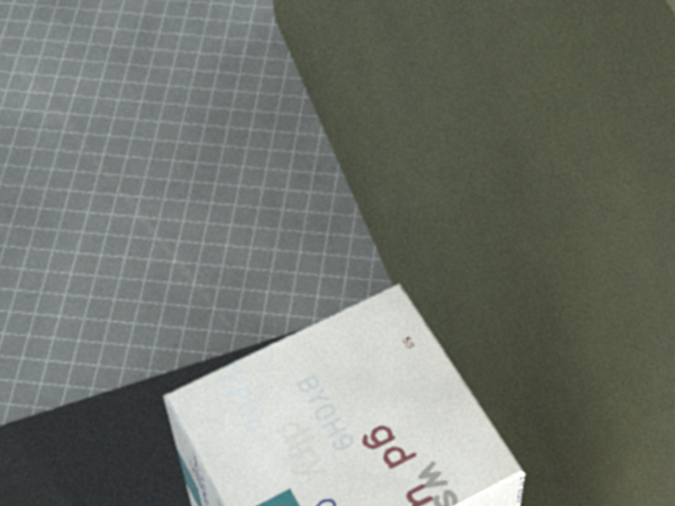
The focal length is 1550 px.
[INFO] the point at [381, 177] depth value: 627 mm.
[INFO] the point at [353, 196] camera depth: 701 mm.
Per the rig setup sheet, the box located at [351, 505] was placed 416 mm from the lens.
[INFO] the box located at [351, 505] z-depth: 416 mm.
